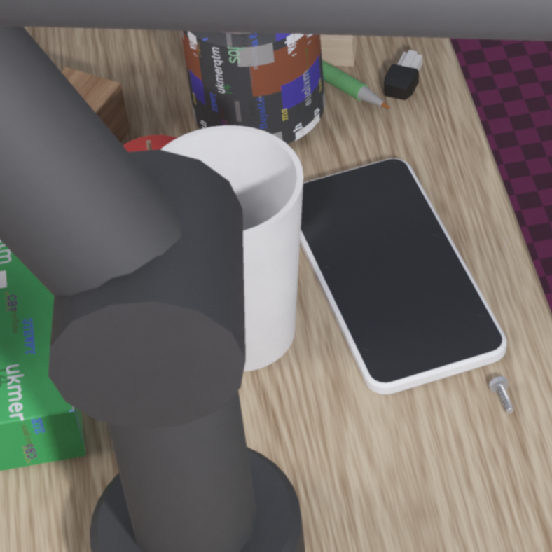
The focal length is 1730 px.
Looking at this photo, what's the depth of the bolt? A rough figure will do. 86cm
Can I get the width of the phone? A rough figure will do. 8cm
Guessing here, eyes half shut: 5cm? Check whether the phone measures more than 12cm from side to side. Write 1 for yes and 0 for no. 0
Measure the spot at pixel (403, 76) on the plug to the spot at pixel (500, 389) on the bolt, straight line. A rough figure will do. 24cm
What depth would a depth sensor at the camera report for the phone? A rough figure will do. 92cm
